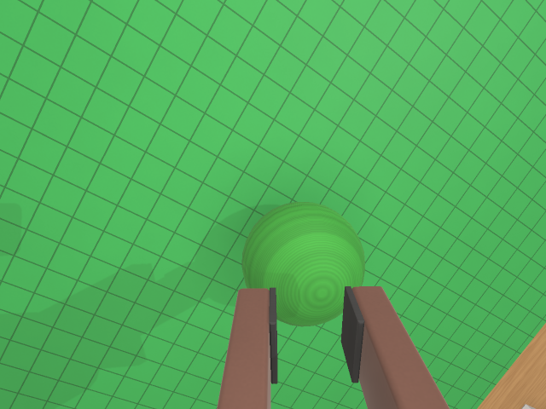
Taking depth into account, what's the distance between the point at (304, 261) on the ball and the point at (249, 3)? 4.9 inches
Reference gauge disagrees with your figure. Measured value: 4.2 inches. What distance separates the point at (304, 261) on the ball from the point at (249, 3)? 4.2 inches
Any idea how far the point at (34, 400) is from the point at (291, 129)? 7.4 inches
